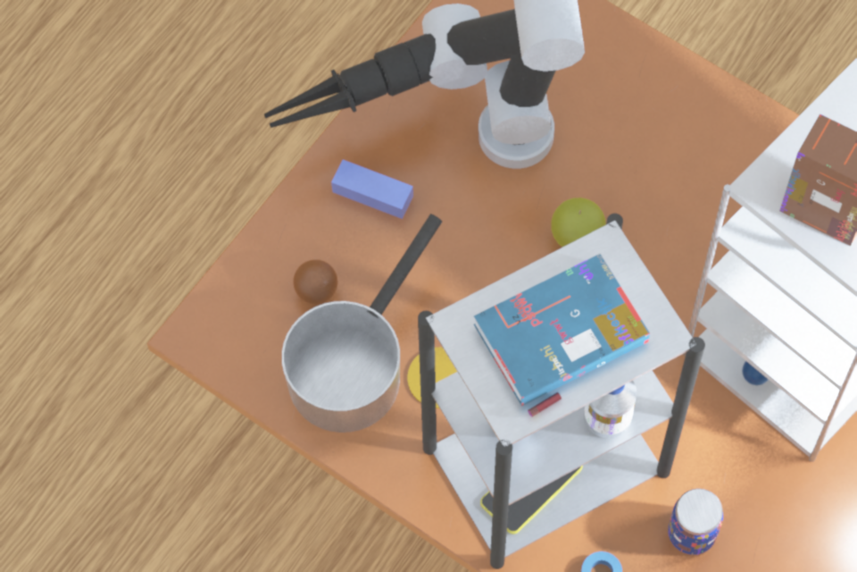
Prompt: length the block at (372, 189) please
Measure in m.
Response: Approx. 0.12m

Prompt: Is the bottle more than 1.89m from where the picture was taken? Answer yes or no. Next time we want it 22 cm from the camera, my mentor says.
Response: Yes

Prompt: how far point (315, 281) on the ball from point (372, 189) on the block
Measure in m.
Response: Approx. 0.19m

